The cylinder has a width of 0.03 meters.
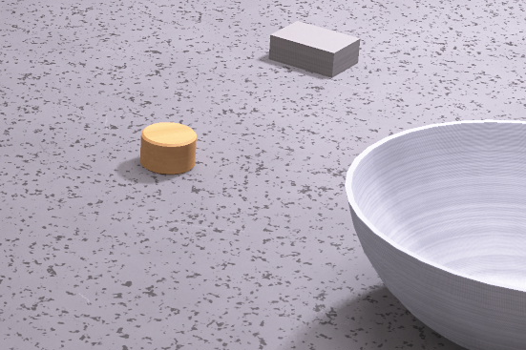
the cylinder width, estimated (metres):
0.03
